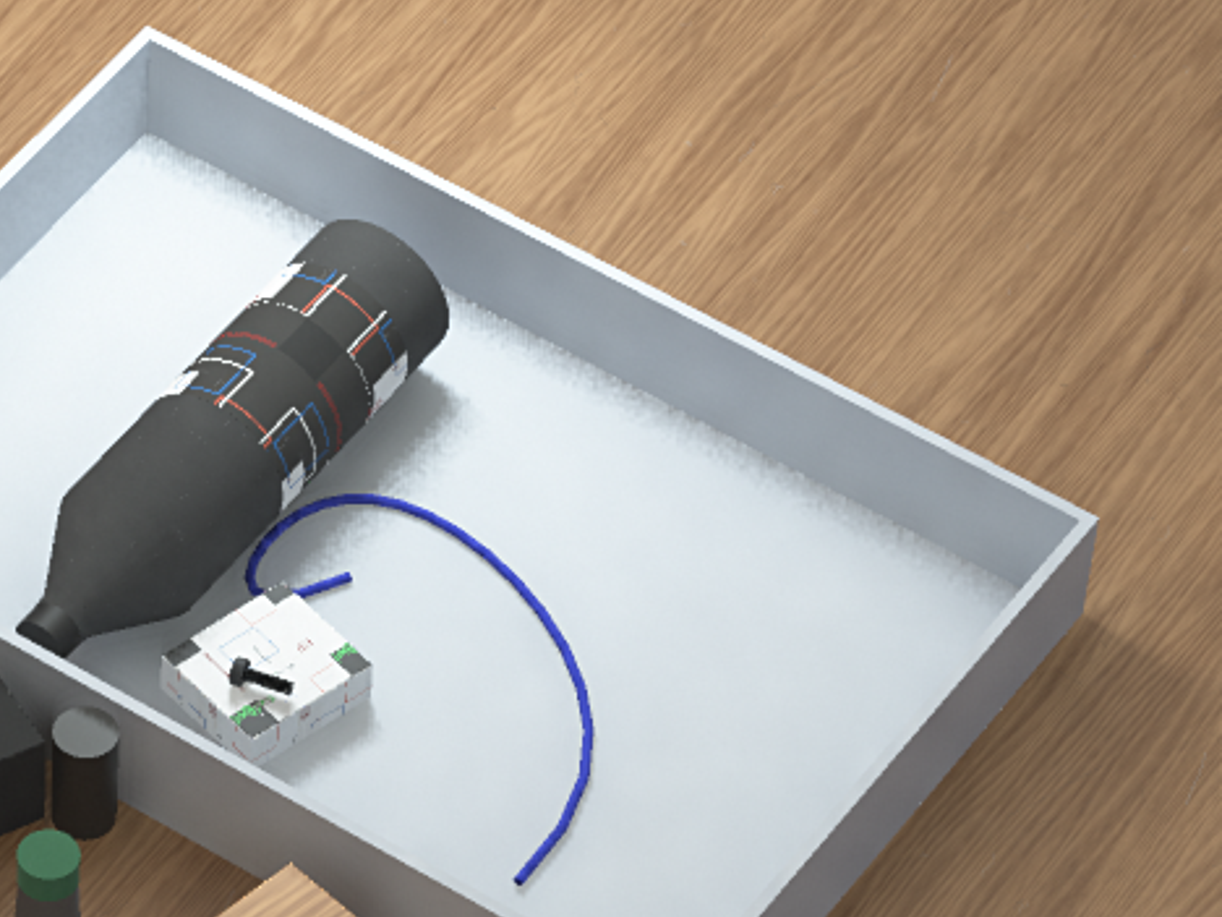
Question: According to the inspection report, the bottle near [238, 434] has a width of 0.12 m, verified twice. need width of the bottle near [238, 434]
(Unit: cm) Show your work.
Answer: Physical size = 12.0 cm, as given
There's nothing to calculate: the width is 12.0 cm.
